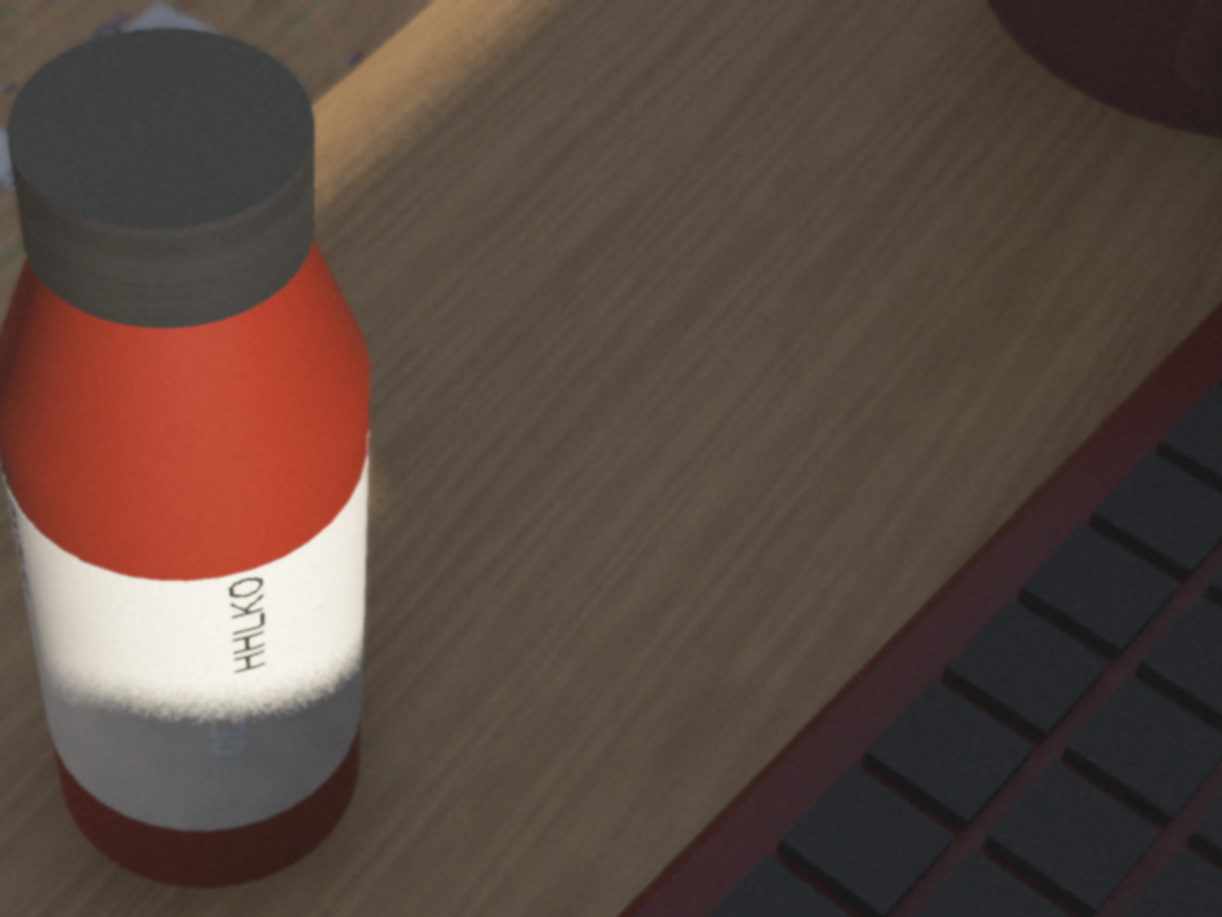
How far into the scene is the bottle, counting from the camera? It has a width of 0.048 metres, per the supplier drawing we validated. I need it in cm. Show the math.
Actual size = 4.8 cm, as given
Opposite edges: (0, 457), (367, 457)
Apparent size = 367 - 0 = 367 px
Focal length ≈ 2100 px
Distance = focal length · actual size / apparent size = 2100 · 4.8 / 367 = 27.5 cm
